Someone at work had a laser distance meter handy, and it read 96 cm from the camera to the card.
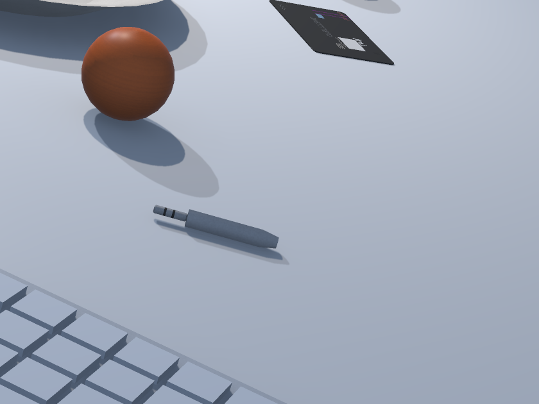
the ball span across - 4.5 cm
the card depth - 96 cm
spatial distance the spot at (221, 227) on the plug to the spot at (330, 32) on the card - 36.3 cm
